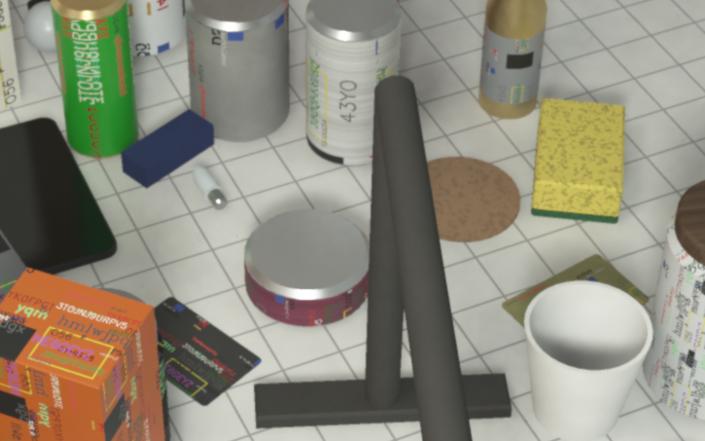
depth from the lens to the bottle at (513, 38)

128.6 cm.

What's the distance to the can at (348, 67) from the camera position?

122.9 cm.

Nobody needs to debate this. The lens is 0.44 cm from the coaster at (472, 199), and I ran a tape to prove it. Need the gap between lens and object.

About 126.8 cm, going by the photo. Is 0.44 cm a typo?

